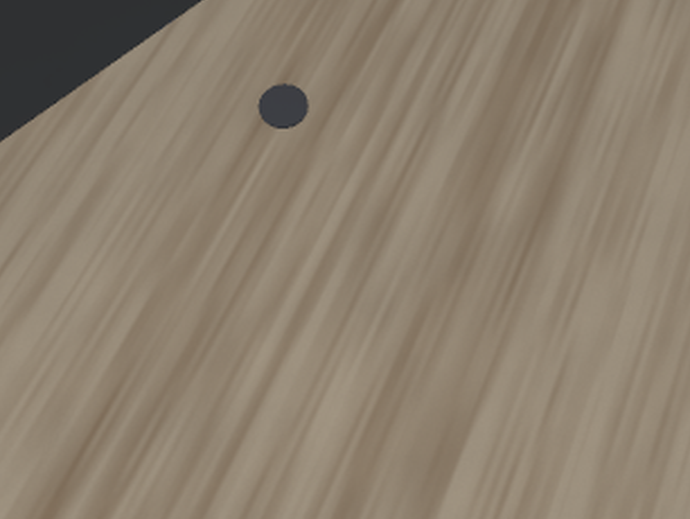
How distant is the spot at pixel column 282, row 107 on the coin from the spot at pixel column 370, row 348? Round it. 10 cm
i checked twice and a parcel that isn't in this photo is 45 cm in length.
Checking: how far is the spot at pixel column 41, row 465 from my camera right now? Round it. 31 cm
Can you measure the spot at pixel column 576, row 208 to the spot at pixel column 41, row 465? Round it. 19 cm
